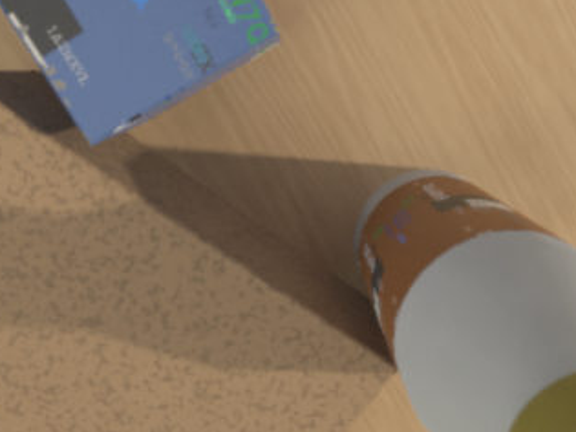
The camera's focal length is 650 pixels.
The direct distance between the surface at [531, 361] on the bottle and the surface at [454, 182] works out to 4 inches.
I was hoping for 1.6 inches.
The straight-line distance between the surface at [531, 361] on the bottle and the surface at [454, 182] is 4 inches.
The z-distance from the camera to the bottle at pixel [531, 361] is 4.2 inches.
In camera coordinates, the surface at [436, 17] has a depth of 8.5 inches.
